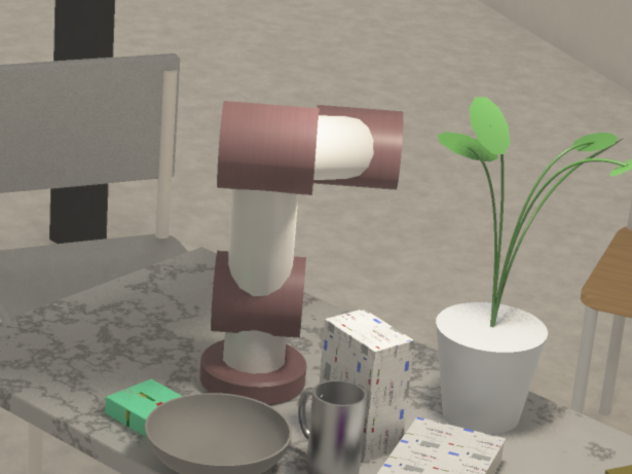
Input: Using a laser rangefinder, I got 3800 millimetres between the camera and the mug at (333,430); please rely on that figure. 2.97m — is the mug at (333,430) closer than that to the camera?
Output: no
